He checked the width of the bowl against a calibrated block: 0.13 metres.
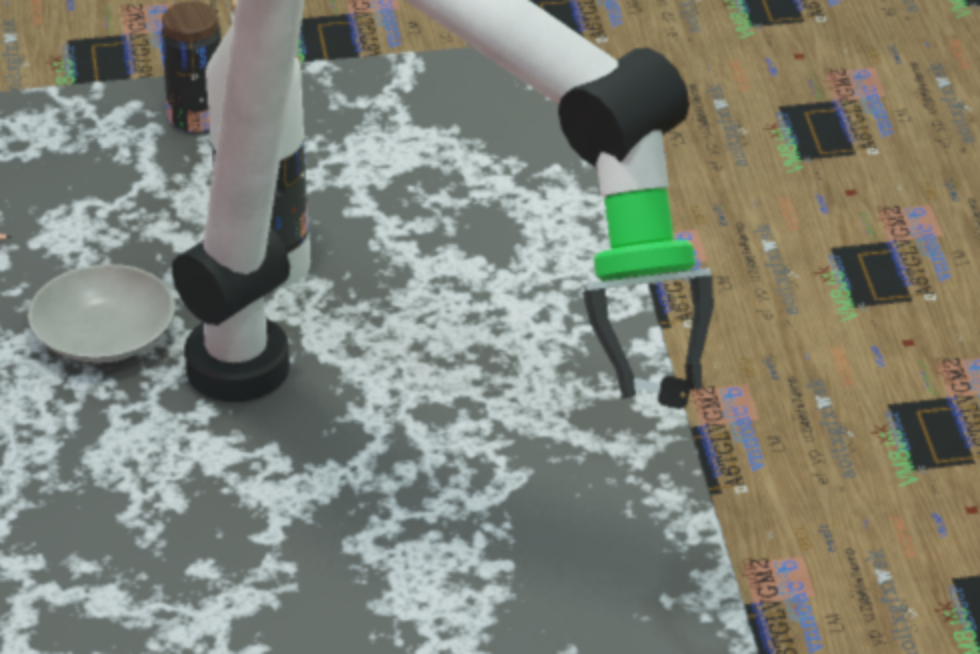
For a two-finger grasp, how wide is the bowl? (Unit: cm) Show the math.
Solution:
Actual span = 13.0 cm, as given
No estimate is needed, so the answer is 13.0 cm.
